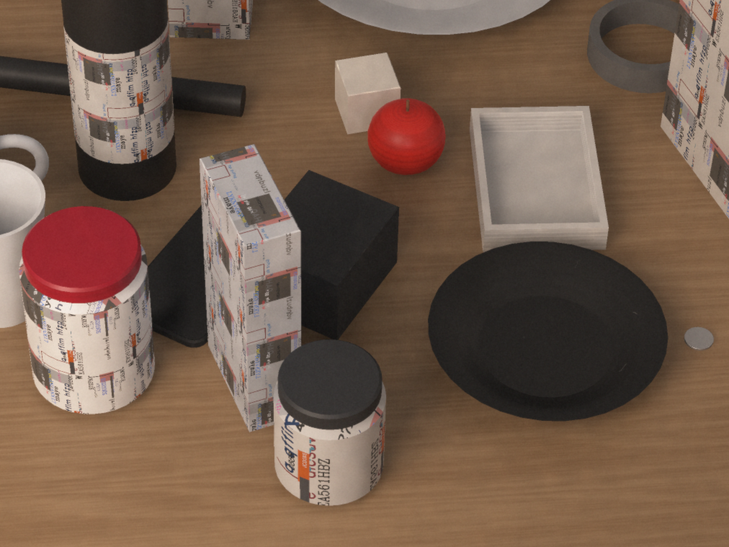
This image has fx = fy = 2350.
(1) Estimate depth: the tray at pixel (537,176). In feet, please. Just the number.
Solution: 6
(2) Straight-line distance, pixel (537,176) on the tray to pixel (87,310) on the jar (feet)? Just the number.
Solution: 1.4
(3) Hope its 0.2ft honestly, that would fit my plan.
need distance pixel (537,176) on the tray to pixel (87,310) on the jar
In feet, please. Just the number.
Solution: 1.4
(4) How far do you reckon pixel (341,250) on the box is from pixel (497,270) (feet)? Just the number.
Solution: 0.4
